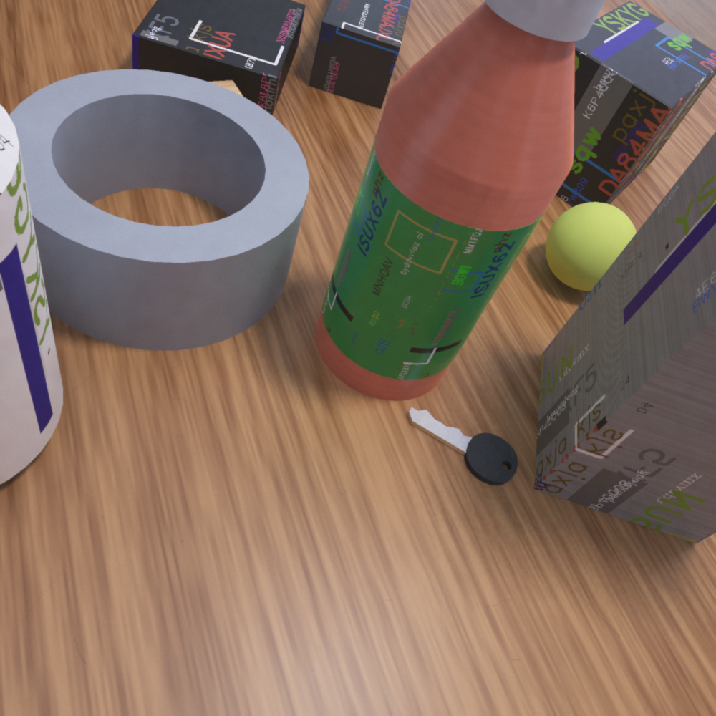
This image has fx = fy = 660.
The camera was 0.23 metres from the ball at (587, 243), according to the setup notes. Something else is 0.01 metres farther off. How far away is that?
0.24 metres.

